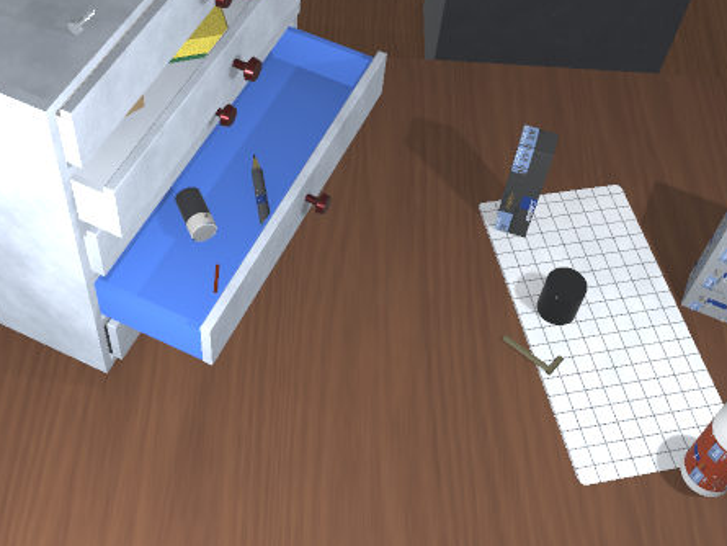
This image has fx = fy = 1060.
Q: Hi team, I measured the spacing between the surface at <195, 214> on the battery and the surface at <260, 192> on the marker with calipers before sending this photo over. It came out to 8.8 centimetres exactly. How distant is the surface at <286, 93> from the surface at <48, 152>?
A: 49.2 centimetres
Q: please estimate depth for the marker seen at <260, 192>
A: 122.2 centimetres
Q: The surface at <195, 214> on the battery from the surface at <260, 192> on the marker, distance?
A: 8.8 centimetres
